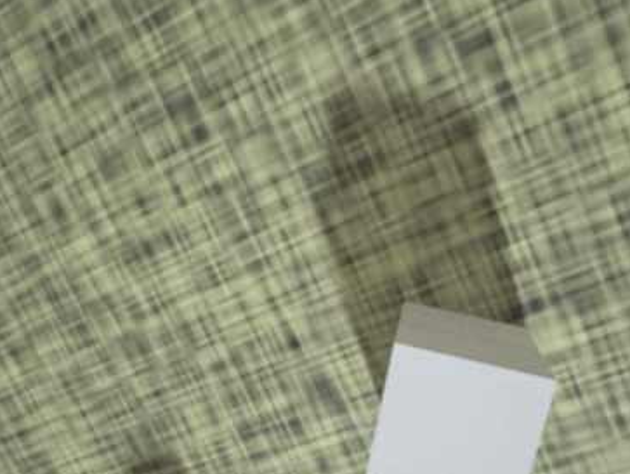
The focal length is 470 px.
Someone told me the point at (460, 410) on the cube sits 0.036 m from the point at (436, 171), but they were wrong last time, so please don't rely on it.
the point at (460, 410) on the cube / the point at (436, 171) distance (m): 0.099
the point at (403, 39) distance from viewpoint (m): 0.198
